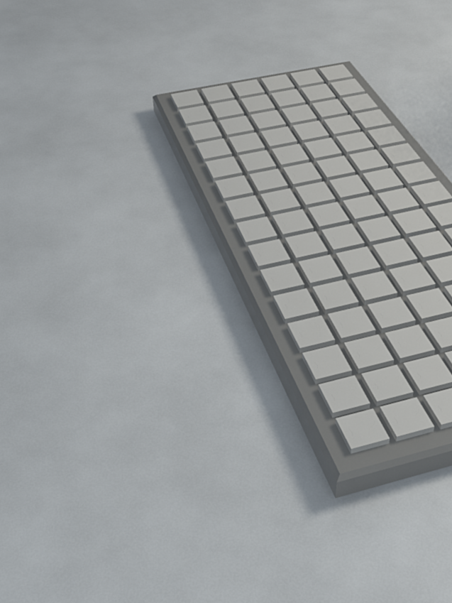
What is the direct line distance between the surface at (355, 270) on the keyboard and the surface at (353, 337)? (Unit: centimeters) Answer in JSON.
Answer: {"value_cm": 4.3}
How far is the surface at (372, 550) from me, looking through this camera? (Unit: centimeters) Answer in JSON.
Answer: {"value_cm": 33.6}
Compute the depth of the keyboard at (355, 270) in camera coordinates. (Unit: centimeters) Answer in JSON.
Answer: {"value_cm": 42.6}
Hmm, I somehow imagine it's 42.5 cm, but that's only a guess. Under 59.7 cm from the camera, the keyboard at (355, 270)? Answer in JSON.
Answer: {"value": true}
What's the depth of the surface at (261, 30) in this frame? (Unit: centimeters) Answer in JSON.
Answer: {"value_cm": 64.6}
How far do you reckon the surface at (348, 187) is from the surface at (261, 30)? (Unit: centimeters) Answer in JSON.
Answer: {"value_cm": 21.9}
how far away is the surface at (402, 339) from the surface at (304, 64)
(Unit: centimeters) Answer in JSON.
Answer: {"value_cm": 27.8}
